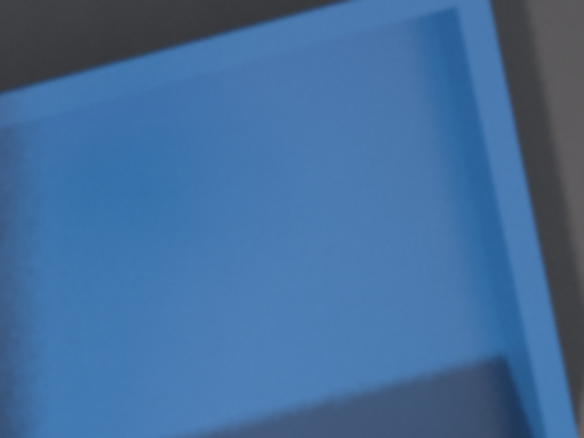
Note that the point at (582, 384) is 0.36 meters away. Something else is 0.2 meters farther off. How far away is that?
0.56 meters.

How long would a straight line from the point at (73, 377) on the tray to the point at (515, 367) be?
Around 0.13 meters.

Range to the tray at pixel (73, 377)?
Around 0.34 meters.

